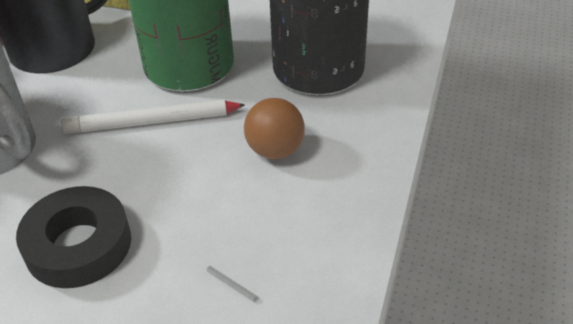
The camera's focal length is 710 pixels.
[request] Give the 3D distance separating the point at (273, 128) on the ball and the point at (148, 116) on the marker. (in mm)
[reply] Approx. 108 mm
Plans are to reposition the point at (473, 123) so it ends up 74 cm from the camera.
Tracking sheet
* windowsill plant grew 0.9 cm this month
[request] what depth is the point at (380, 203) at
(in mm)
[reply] Approx. 470 mm
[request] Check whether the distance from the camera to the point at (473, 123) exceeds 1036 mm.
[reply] Yes
